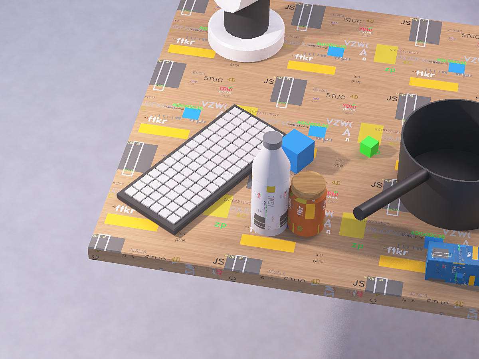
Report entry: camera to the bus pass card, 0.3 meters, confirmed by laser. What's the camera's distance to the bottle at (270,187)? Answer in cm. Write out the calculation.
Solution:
Actual span ≈ 5.9 cm
Endpoints: (252, 182), (289, 184)
Span in the image = √((289 − 252)² + (184 − 182)²) = 37 px
Focal length ≈ 1390 px
Depth = focal length × actual span / span in the image = 1390 × 5.9 / 37 = 221.6 cm
